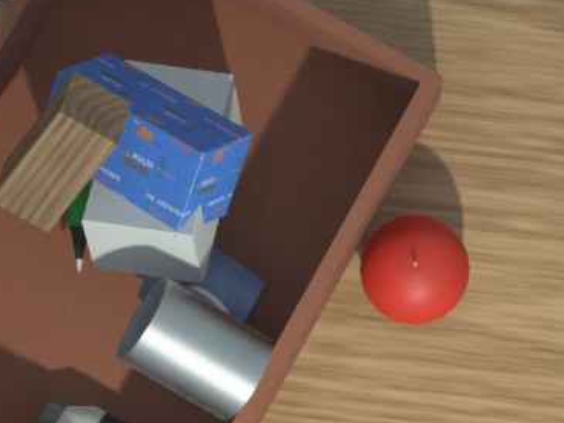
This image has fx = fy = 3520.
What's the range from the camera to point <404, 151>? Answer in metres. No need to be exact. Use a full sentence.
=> The distance between the lens and point <404, 151> is 2.6 m.
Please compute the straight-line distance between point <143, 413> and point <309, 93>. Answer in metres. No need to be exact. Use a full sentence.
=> A string stretched from point <143, 413> to point <309, 93> would measure 0.3 m.
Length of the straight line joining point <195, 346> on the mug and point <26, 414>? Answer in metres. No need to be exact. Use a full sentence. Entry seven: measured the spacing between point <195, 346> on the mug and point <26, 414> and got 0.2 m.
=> Between point <195, 346> on the mug and point <26, 414>, the distance is 0.2 m.
